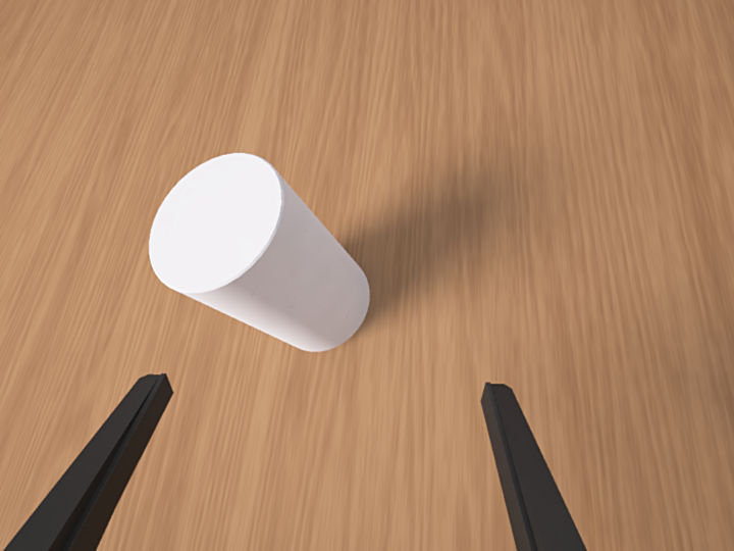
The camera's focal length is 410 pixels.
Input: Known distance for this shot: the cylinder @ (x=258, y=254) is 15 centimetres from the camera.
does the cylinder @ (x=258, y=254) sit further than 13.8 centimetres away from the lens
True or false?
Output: True.
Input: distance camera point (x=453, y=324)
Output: ~22.4 centimetres.
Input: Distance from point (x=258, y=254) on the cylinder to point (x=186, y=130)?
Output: ~27.8 centimetres.
